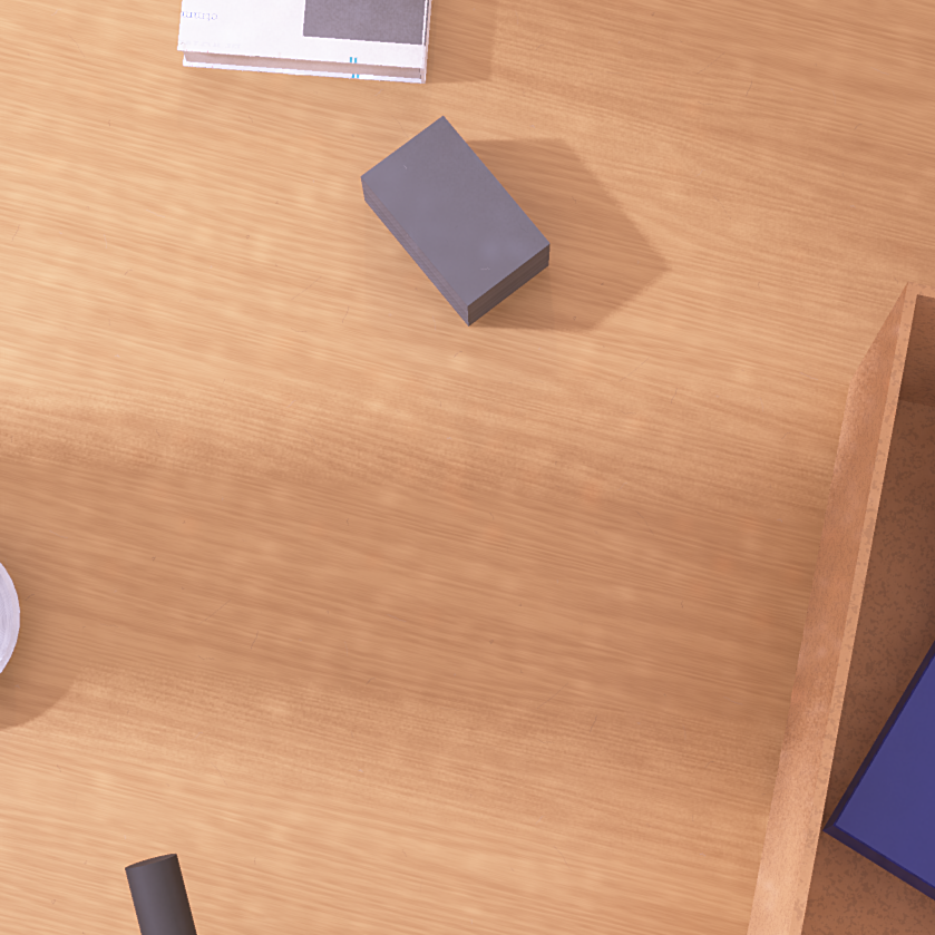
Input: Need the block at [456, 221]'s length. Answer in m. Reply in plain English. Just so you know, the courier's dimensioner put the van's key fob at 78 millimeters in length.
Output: About 0.087 meters, I think.
